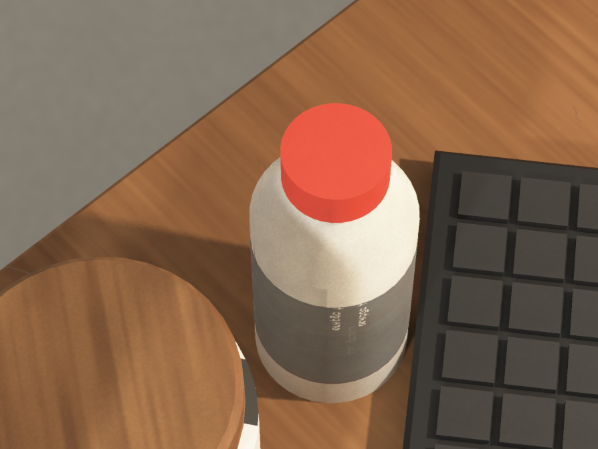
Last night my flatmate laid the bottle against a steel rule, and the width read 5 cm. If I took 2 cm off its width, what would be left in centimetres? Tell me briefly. That would be 3 cm.
